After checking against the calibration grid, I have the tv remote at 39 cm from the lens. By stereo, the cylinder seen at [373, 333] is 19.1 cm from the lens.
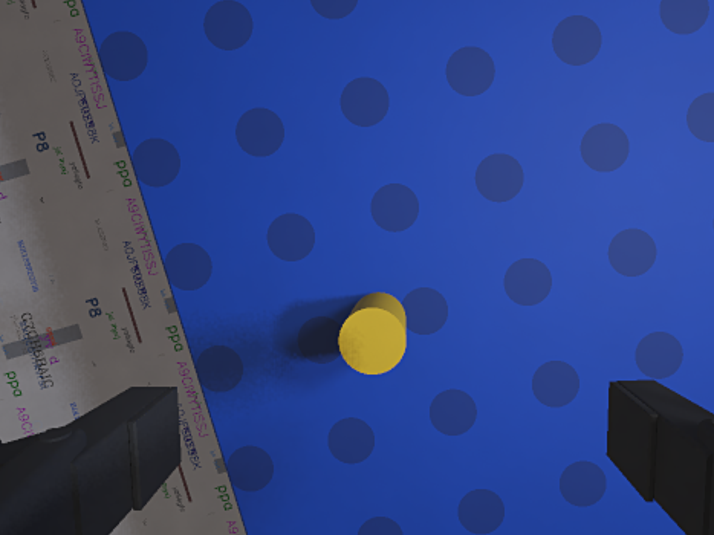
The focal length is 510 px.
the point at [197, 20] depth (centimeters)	23.7
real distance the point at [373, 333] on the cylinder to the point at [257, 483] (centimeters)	11.1
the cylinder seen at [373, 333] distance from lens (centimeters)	19.1
